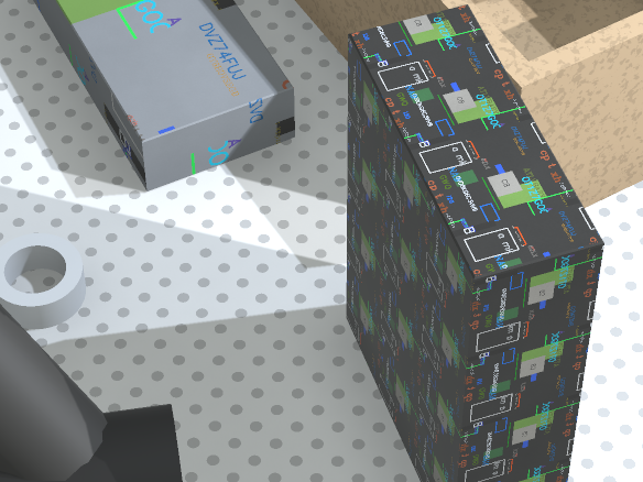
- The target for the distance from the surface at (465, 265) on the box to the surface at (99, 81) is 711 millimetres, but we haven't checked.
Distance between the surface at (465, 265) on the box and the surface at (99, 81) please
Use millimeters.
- About 369 millimetres apart.
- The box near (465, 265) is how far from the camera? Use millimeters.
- Looks like 830 millimetres.
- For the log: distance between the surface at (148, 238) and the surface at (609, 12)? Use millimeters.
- Looks like 311 millimetres.
